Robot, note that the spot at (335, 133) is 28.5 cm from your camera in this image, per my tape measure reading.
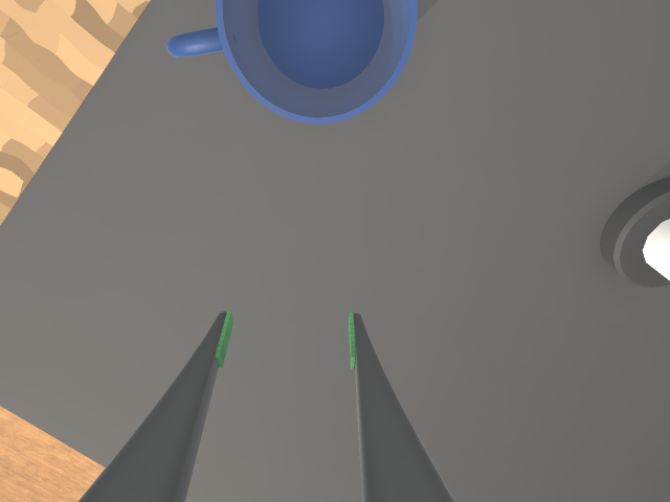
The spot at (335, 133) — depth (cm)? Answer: 28.5 cm.
